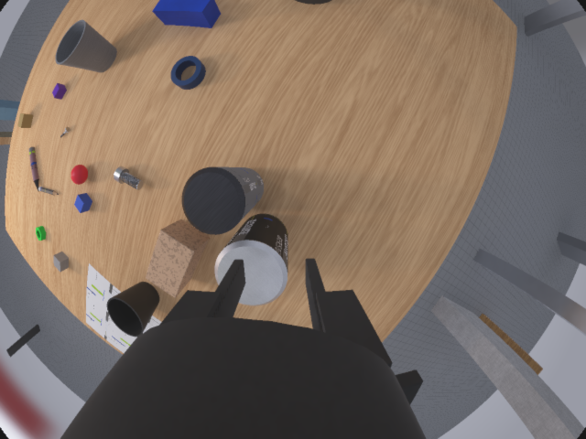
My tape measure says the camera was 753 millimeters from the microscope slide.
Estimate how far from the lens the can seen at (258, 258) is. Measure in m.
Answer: 0.182 metres
